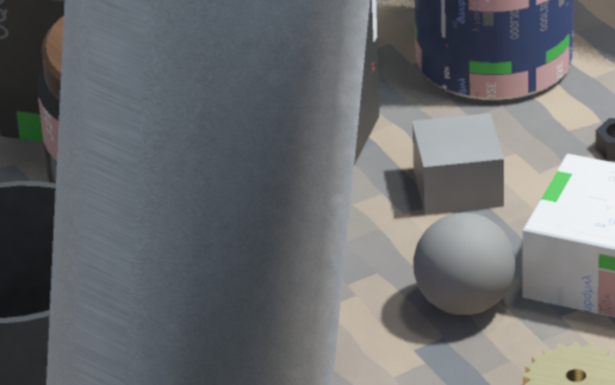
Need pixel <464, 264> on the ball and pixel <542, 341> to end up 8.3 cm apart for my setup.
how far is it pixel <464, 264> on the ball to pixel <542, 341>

roughly 4.8 cm

